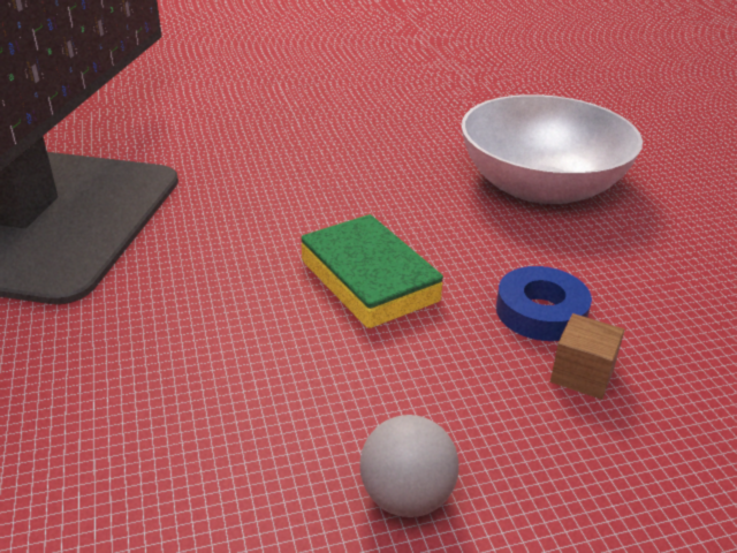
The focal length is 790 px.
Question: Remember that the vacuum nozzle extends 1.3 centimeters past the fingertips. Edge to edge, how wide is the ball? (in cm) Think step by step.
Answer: Distance ≈ 43.6 cm
Opposite edges: (362, 481), (455, 450)
Apparent size = √((455 − 362)² + (481 − 450)²) = 98 px
Physical size = distance × apparent size / focal length = 43.6 × 98 / 790 = 5.4 cm
